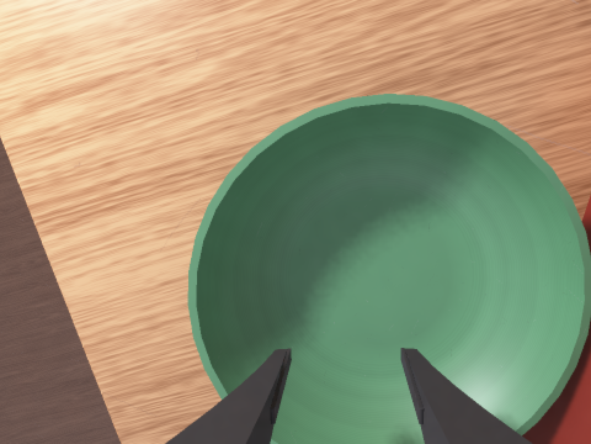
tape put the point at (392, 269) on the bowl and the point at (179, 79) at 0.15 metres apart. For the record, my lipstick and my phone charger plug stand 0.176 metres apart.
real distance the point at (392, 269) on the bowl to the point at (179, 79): 0.15 metres
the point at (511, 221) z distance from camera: 0.199 metres
